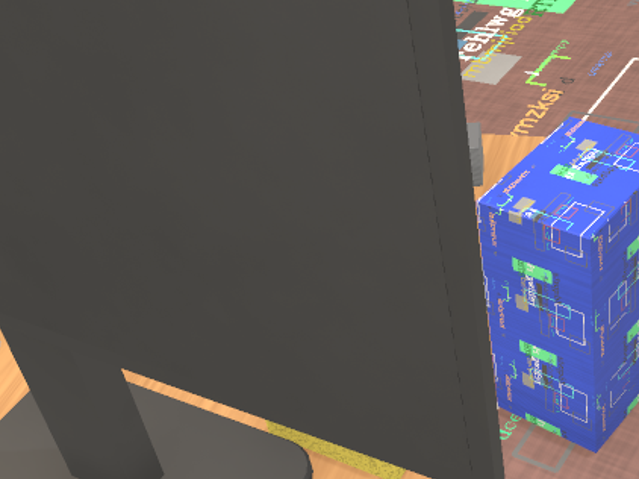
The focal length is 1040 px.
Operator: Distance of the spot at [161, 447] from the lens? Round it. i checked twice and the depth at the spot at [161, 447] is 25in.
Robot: 25in
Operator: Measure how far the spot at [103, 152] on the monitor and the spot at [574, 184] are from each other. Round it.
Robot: 10in
